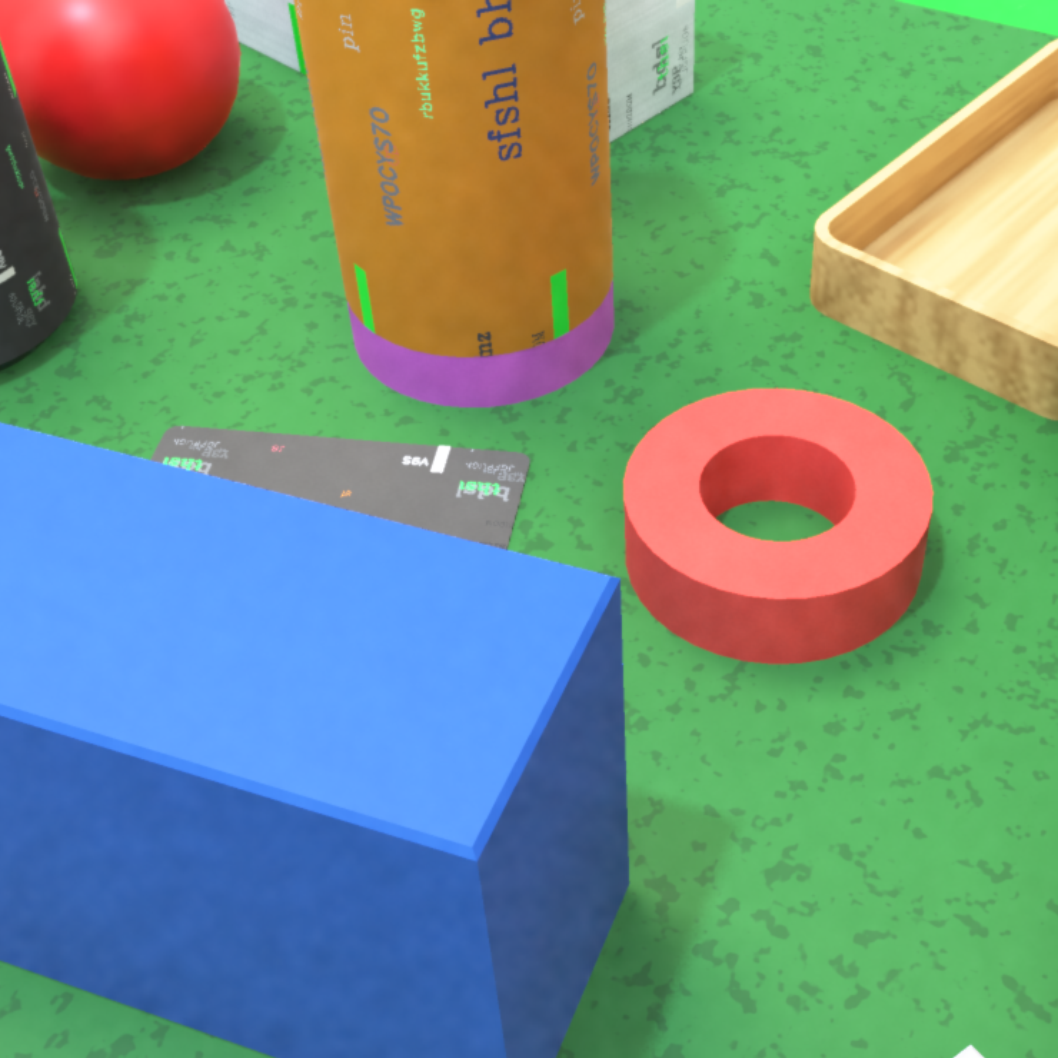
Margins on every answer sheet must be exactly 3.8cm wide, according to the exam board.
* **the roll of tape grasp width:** 6cm
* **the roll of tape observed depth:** 30.9cm
